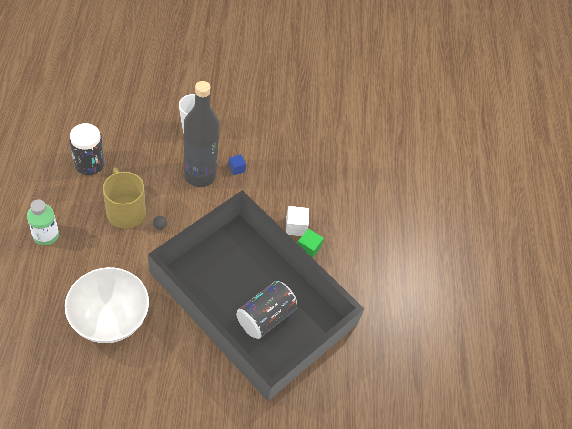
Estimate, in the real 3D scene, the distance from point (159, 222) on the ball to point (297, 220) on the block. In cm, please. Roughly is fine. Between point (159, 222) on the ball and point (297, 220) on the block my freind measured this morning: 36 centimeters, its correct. 36 centimeters
